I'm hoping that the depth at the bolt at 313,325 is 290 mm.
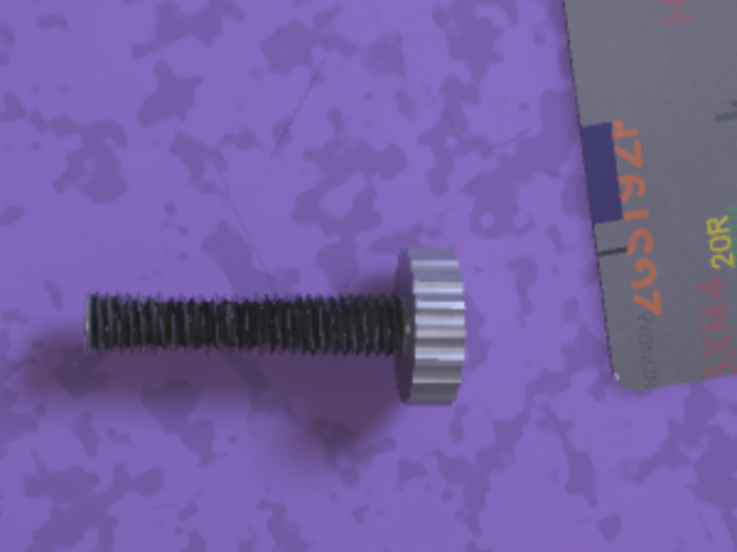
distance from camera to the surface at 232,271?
165 mm.

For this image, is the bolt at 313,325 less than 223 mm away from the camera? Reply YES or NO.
YES.

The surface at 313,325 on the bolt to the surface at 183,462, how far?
30 mm.

